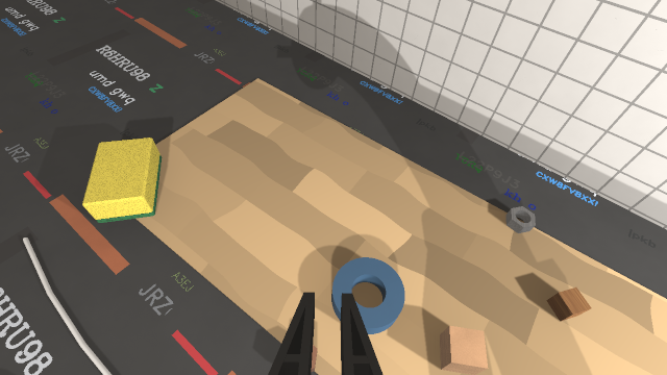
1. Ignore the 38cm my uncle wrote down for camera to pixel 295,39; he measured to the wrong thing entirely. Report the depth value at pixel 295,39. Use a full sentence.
Relative to the camera, pixel 295,39 sits at a depth of 93cm.
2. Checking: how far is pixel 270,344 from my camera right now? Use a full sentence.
Pixel 270,344 has a depth from the camera of 31.3cm.
